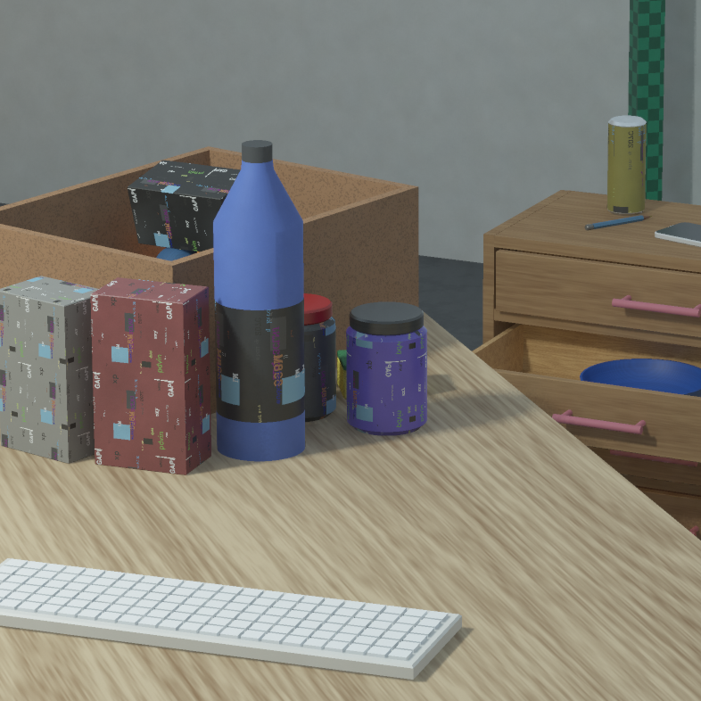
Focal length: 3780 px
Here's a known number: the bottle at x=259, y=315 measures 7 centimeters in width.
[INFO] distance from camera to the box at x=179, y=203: 322 centimeters
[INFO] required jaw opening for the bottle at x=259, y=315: 7 centimeters
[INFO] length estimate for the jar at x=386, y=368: 11 centimeters
